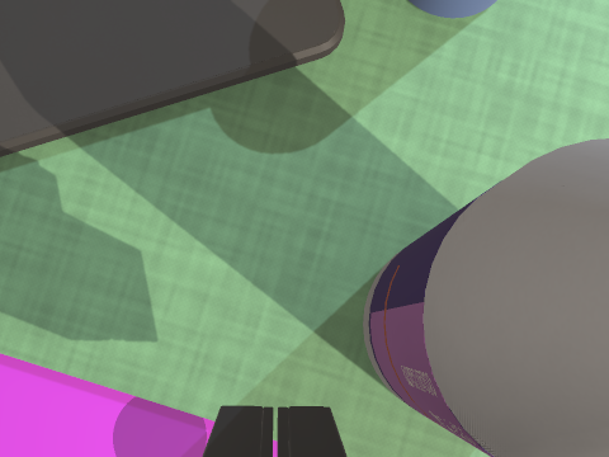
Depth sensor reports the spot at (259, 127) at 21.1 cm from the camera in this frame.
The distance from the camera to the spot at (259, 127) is 21.1 cm.
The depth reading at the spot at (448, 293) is 10 cm.
